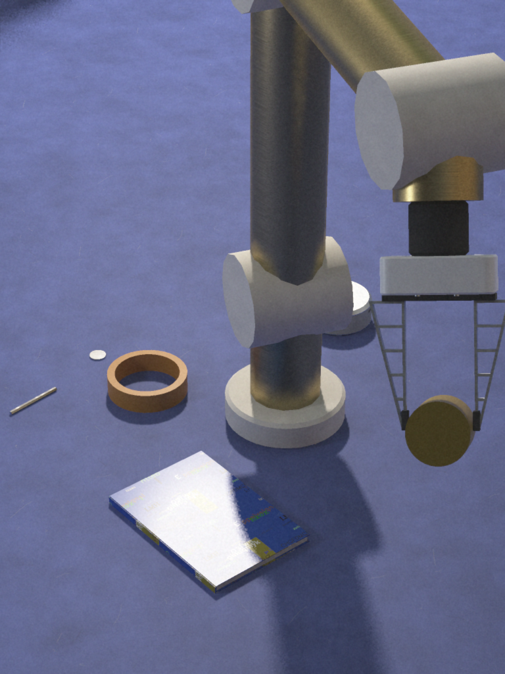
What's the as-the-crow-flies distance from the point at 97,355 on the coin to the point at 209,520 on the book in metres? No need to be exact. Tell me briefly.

Roughly 0.3 m in a straight line.

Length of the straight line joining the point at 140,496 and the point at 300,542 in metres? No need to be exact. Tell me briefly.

Close to 0.2 m.

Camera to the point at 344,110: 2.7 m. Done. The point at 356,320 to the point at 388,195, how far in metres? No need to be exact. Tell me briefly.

It comes to 0.4 m.

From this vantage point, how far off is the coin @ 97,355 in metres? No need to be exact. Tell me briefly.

It's 2.1 m away.

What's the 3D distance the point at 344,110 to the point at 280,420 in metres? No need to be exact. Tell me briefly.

It comes to 0.9 m.

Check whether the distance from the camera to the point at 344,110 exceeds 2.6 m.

yes

